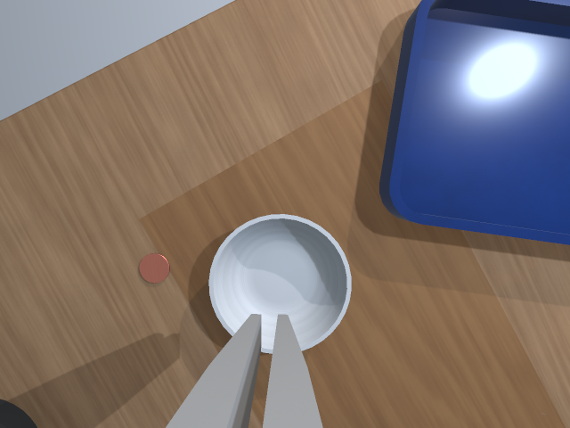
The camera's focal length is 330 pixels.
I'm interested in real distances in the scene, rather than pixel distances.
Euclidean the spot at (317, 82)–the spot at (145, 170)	143 millimetres.
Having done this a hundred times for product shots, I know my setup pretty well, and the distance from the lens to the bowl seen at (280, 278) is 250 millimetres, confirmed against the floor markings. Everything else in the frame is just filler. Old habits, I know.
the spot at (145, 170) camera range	248 millimetres.
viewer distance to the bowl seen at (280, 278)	250 millimetres.
